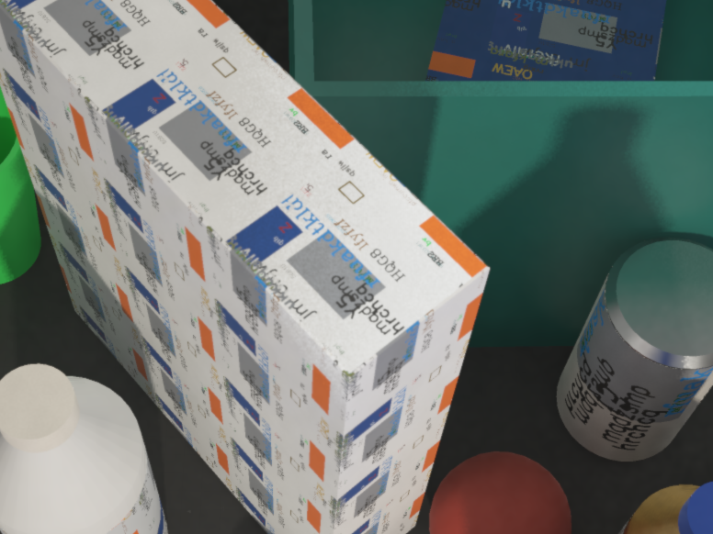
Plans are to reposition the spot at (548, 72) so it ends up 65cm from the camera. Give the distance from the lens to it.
72.5cm
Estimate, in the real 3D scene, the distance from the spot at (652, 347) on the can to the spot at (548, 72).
24.2cm
